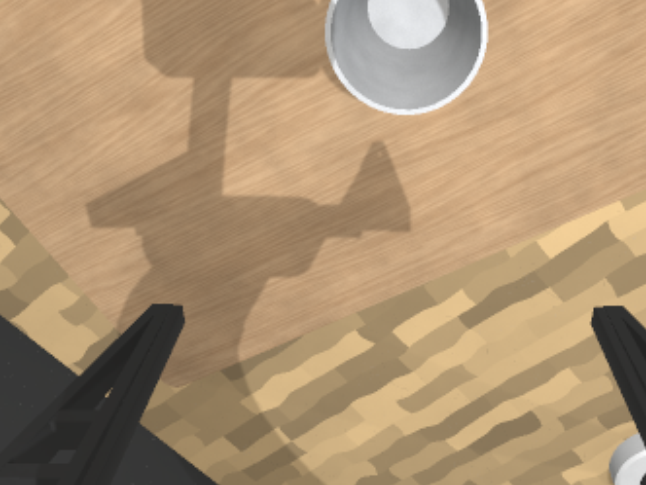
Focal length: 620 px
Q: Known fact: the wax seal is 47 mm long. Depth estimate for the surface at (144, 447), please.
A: The distance between the lens and the surface at (144, 447) is 712 mm.
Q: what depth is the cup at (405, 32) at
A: The z-distance from the camera to the cup at (405, 32) is 406 mm.
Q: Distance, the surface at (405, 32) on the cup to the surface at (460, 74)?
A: A straight line from the surface at (405, 32) on the cup to the surface at (460, 74) would be 89 mm long.
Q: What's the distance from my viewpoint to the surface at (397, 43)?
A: The camera sees the surface at (397, 43) at a depth of 410 mm.
